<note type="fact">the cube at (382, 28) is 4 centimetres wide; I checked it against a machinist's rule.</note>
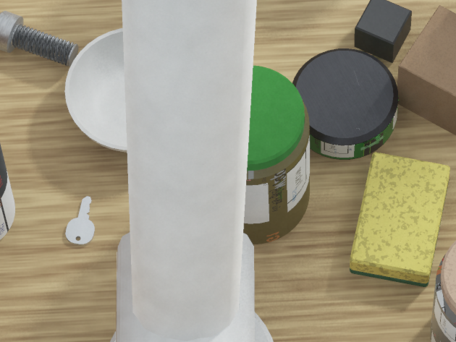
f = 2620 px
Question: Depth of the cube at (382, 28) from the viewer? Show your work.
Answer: Actual size ~ 4.0 cm (as stated)
Endpoints: (359, 18), (405, 38)
Apparent size = sqrt((405 - 359)**2 + (38 - 18)**2) = 50 px
Distance = focal length * actual size / apparent size = 2620 * 4.0 / 50 = 209.6 cm
